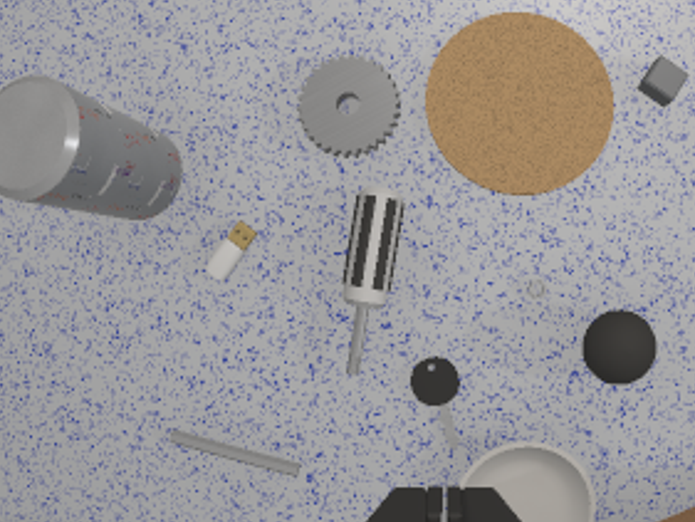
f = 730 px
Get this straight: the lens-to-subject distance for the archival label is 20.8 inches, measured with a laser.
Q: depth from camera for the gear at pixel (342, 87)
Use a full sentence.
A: The scene depth at the gear at pixel (342, 87) is 15.3 inches.
